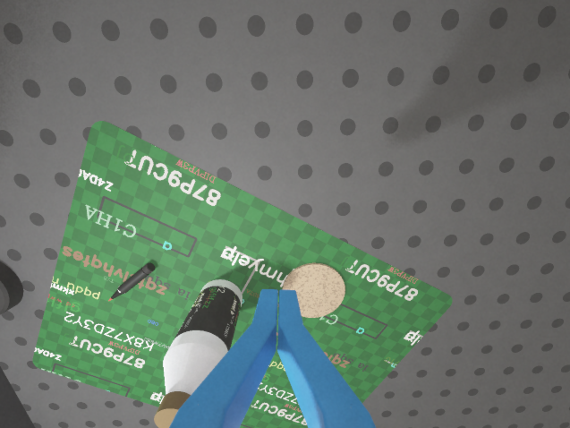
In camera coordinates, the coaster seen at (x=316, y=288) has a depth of 32 centimeters.
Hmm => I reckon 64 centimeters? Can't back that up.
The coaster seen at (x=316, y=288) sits 32 centimeters from the camera.
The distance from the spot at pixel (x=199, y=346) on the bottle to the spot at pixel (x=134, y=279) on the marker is 15 centimeters.
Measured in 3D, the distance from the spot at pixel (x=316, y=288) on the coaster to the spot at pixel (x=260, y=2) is 34 centimeters.
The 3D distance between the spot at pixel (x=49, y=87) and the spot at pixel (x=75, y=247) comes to 20 centimeters.
